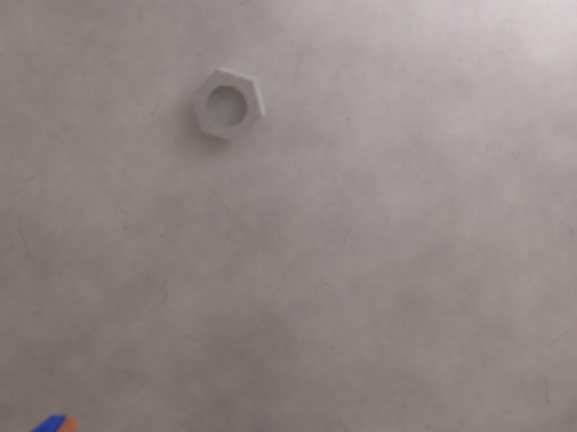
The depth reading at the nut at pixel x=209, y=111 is 13.1 inches.
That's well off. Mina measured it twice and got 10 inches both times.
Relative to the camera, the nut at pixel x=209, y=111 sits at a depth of 10 inches.
